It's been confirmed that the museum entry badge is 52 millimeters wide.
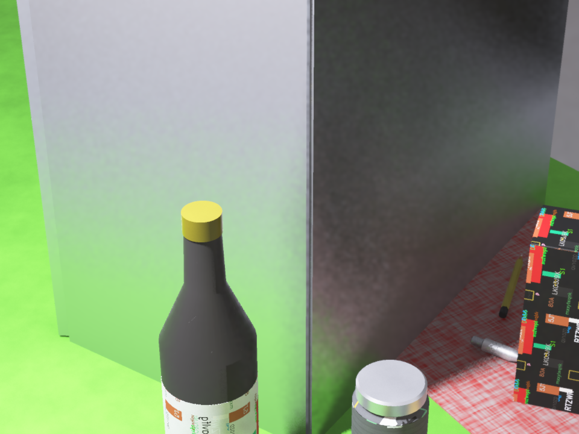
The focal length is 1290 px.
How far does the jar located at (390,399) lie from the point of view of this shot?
Estimated at 1016 millimeters.

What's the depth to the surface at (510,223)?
Depth: 1435 millimeters.

